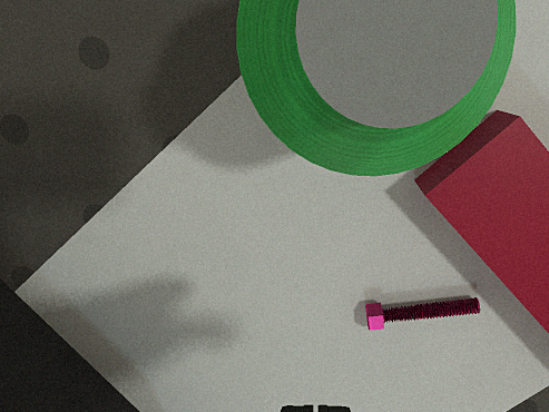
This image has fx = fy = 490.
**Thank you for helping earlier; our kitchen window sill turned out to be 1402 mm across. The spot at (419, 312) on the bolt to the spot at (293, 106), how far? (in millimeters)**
around 154 millimetres

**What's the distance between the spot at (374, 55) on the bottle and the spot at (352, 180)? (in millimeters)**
around 149 millimetres

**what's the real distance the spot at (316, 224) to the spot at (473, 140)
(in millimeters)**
around 78 millimetres

